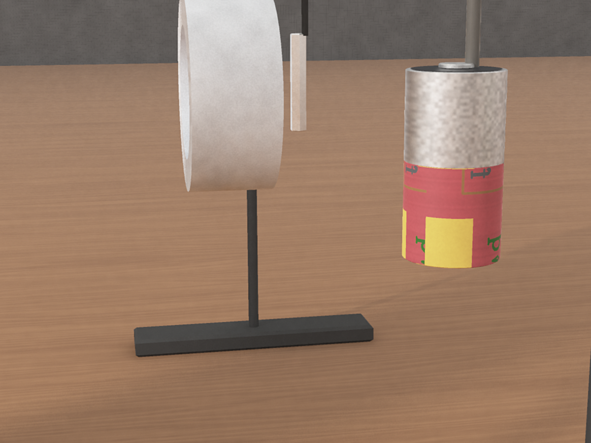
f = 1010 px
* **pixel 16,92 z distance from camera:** 254.2 cm
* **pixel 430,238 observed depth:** 25.9 cm
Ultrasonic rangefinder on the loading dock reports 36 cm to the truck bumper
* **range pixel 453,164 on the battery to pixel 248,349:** 44.1 cm
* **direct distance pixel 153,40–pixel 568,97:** 173.5 cm
